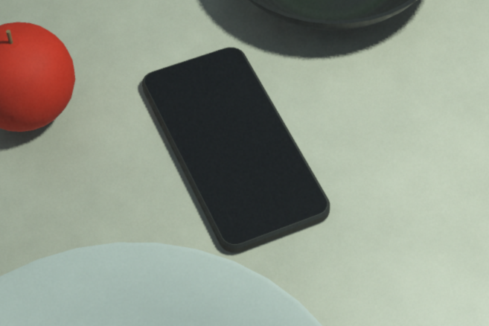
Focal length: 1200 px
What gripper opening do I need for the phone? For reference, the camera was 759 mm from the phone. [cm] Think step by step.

Distance = 75.9 cm (your figure)
Opposite edges: (184, 172), (283, 122)
Apparent size = sqrt((283 - 184)^2 + (172 - 122)^2) = 111 px
Actual size = distance * apparent size / focal length = 75.9 * 111 / 1200 = 7.0 cm
